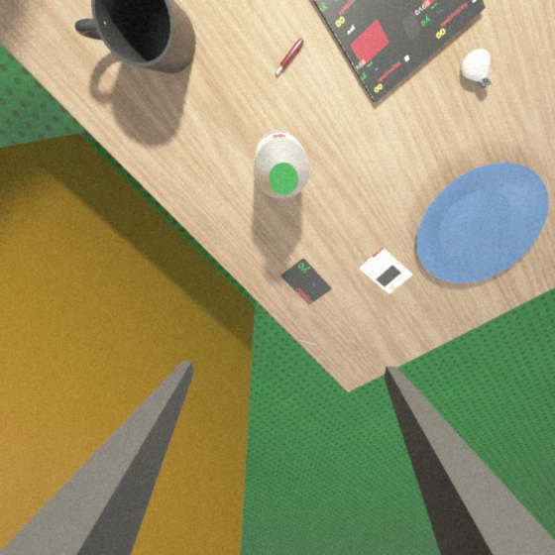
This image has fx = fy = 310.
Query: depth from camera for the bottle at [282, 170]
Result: 30.7cm
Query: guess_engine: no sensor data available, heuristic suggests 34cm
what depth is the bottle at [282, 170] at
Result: 30.7cm
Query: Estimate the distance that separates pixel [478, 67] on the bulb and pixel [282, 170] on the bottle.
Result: 29.3cm
